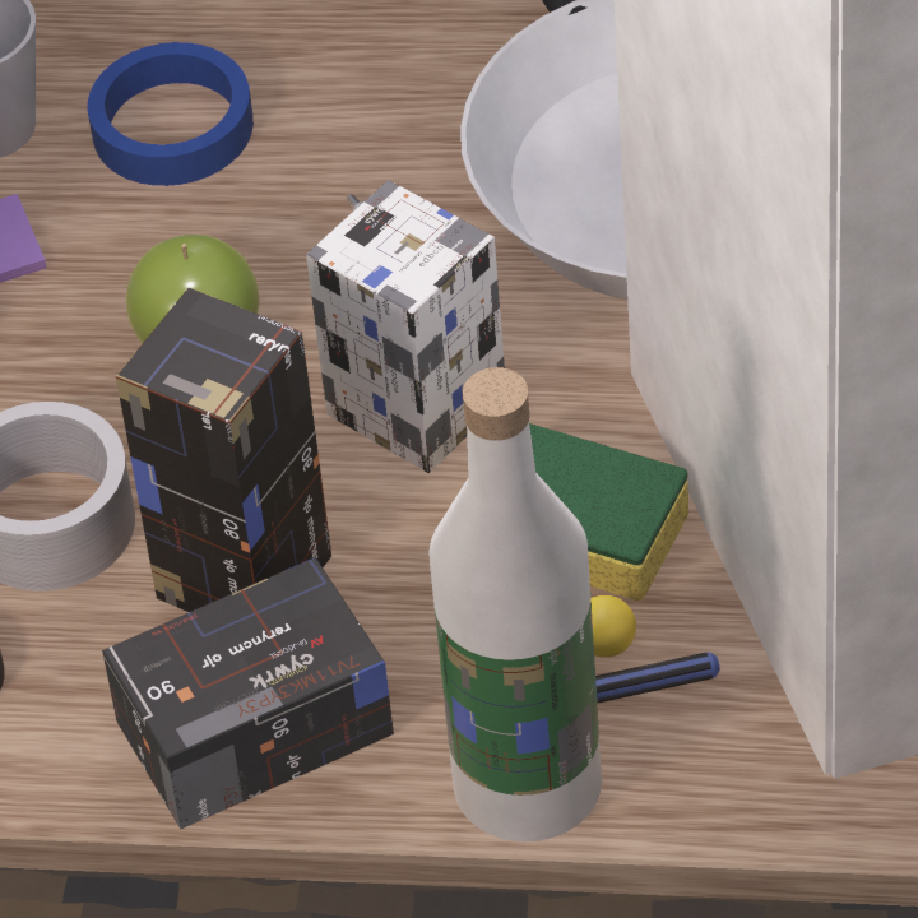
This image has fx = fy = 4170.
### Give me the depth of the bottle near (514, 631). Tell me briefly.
The range from the camera to the bottle near (514, 631) is 1.99 m.

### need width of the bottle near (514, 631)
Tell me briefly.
Edge to edge, the bottle near (514, 631) spans 0.07 m.

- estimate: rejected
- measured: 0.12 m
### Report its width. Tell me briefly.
The bottle near (514, 631) has a width of 0.12 m.

